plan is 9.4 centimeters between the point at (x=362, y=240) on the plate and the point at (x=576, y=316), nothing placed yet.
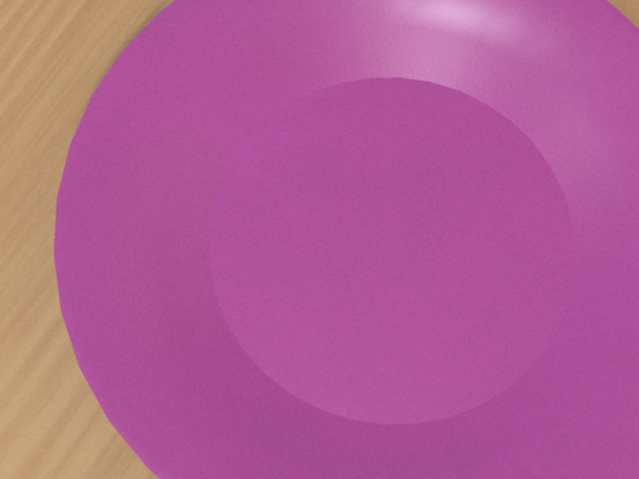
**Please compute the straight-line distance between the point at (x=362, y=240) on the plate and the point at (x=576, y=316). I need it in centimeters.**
6.2cm

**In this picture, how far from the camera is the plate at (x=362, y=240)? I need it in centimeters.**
32.4cm

